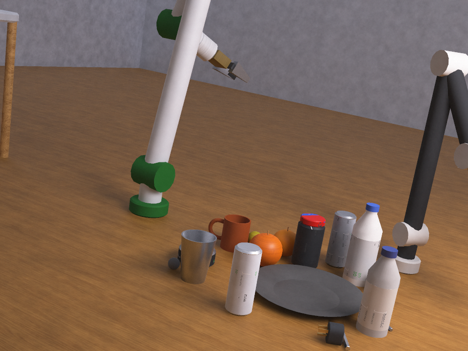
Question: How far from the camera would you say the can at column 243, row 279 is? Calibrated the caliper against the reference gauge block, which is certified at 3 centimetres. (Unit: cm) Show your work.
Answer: True size ~ 5.2 cm
Endpoints: (229, 277), (256, 281)
Apparent size = sqrt((256 - 229)**2 + (281 - 277)**2) = 27 px
Focal length ~ 610 px
Depth = focal length * true size / apparent size = 610 * 5.2 / 27 = 117.5 cm
